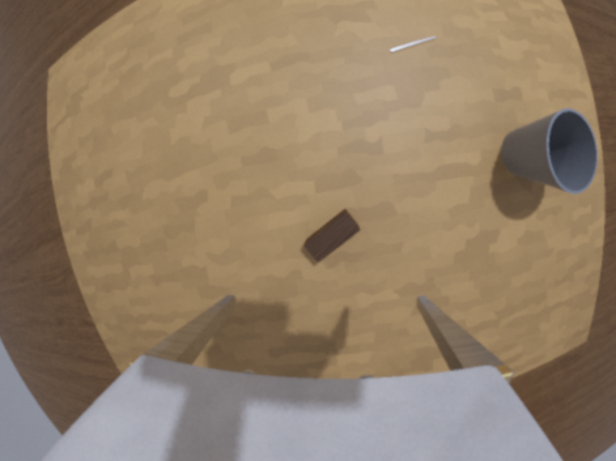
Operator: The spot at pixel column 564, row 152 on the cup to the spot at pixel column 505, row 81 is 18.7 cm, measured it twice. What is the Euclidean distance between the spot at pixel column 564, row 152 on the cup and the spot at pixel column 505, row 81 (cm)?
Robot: 18.7 cm
